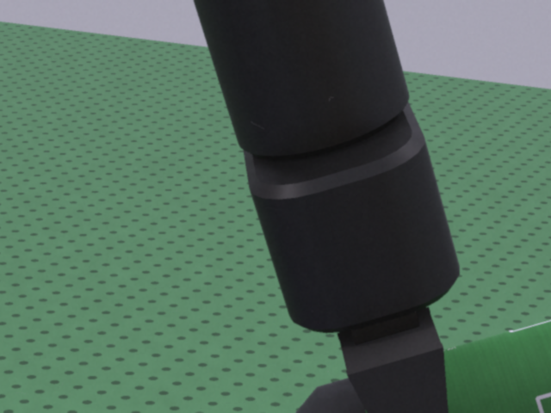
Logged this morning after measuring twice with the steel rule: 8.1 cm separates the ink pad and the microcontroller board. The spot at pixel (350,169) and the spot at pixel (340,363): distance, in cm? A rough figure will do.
251
